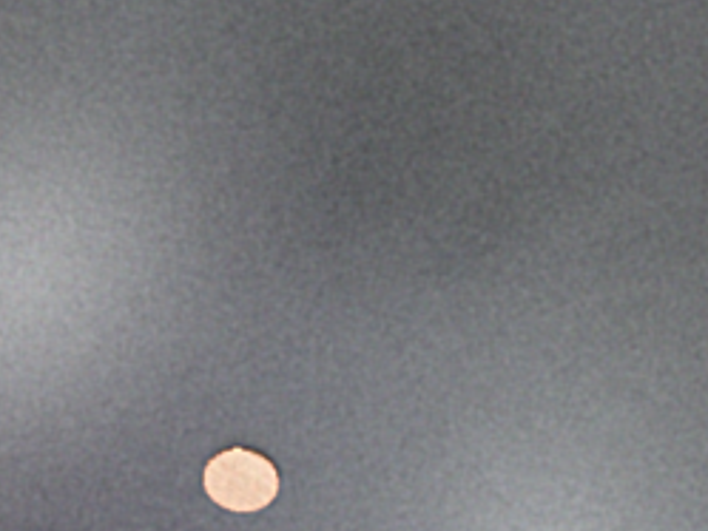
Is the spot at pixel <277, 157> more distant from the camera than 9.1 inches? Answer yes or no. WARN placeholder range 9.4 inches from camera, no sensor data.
No.

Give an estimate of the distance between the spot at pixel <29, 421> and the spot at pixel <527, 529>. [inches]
5.3 inches.

